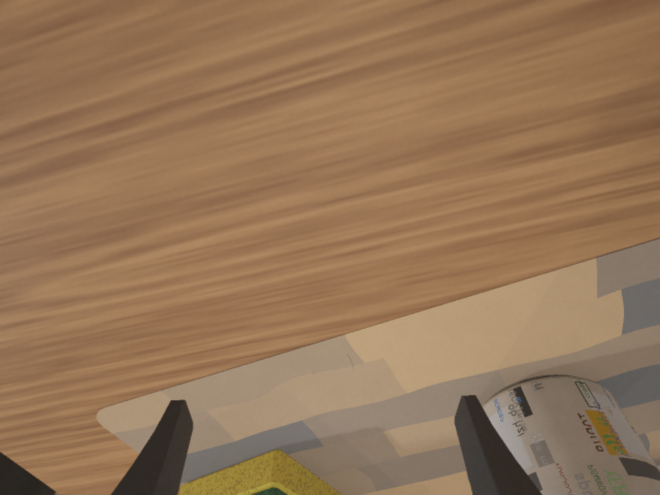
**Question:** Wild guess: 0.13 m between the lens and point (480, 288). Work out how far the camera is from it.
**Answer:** 0.16 m

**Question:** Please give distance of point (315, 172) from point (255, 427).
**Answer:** 0.144 m

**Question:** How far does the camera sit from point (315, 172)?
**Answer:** 0.131 m

